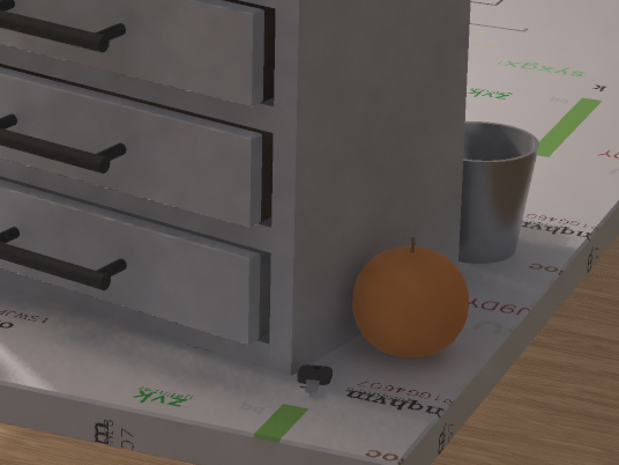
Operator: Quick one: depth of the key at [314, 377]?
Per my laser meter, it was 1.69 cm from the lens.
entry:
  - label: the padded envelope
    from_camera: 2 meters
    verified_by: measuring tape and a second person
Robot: 1.69 cm can't be right. It looks like about 1.69 meters.
